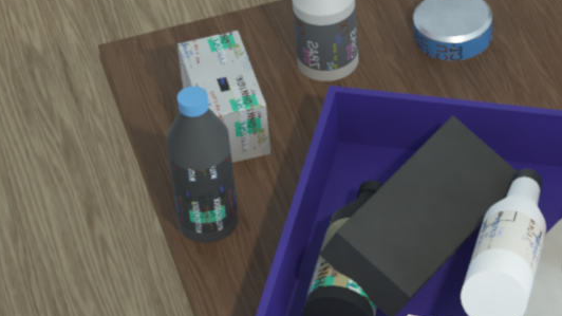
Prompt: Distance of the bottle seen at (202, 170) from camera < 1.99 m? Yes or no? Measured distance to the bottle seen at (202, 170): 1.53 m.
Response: yes

